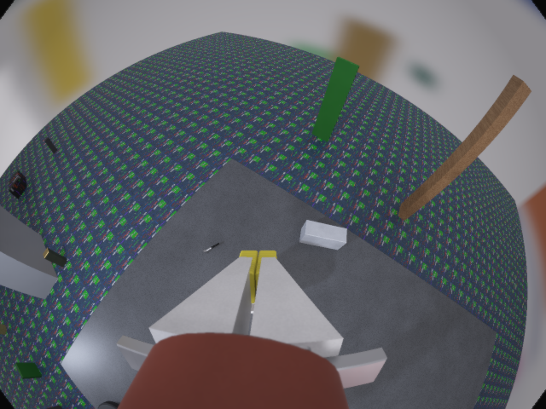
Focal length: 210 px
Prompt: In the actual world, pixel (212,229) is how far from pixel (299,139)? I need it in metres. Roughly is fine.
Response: ~1.78 meters

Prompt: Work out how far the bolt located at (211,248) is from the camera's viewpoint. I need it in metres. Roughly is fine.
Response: ~0.4 meters

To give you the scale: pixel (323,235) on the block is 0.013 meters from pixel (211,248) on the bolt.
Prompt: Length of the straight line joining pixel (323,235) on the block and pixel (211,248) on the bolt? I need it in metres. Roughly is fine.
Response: It looks closer to 0.23 meters, so I'd double-check that 0.013 meters.

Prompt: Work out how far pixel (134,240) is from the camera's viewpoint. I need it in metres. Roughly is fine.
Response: ~1.28 meters

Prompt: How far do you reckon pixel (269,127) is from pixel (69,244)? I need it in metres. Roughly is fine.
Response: ~2.27 meters

